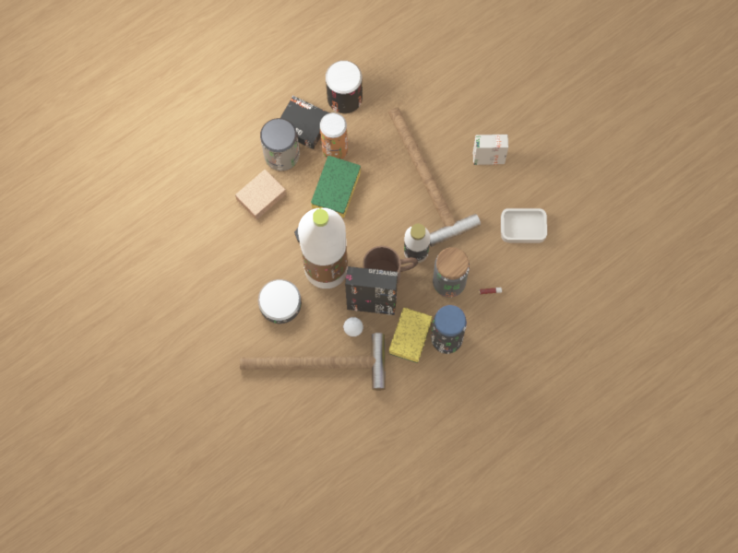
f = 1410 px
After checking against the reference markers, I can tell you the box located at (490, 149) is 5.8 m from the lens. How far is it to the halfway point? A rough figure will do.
2.9 m
